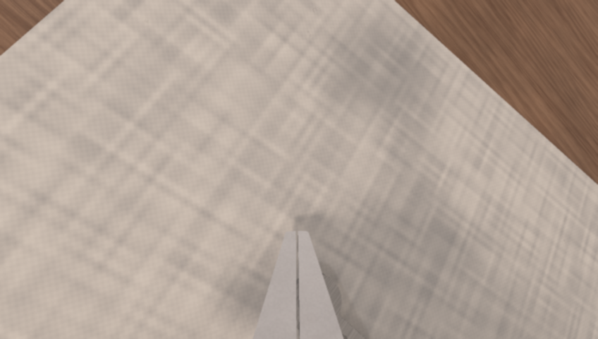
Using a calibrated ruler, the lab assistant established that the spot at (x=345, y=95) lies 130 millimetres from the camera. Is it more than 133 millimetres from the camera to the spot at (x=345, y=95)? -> No.
